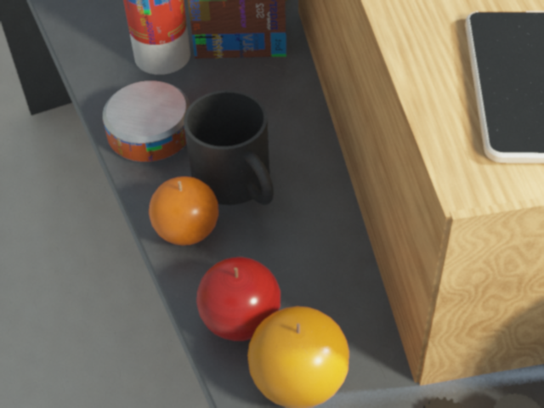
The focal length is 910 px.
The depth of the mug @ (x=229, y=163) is 31.3 inches.
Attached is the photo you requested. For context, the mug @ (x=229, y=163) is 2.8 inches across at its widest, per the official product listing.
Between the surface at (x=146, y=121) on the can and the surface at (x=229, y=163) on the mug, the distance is 4.5 inches.
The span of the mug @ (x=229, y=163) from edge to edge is 2.8 inches.
